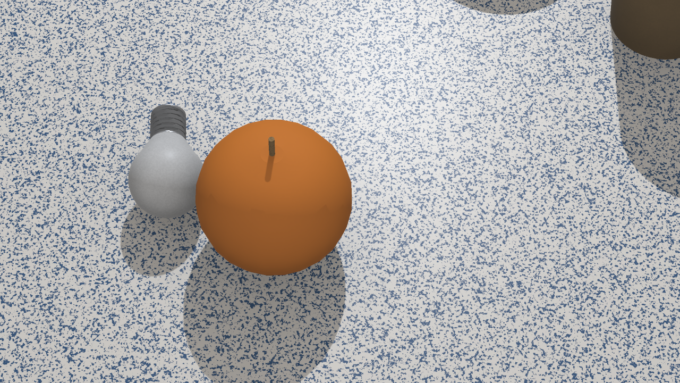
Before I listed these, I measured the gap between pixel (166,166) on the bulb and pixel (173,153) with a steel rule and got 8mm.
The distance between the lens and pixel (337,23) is 707mm.
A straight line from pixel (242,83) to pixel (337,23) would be 66mm long.
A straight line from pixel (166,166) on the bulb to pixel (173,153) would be 8mm long.
